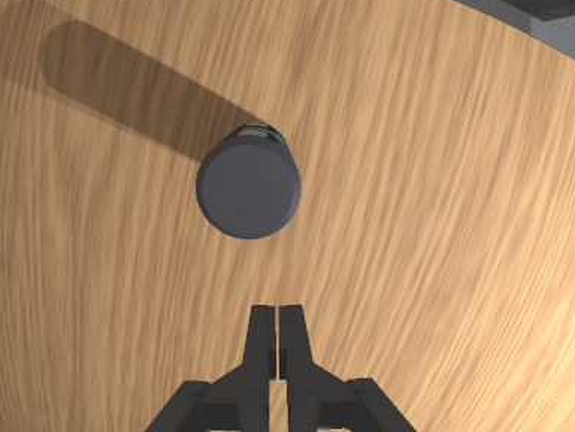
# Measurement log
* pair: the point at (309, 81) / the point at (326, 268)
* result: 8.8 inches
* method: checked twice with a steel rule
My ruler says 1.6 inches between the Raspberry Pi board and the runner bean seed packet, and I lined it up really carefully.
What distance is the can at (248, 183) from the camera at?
roughly 10.6 inches

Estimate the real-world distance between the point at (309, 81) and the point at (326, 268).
8.8 inches

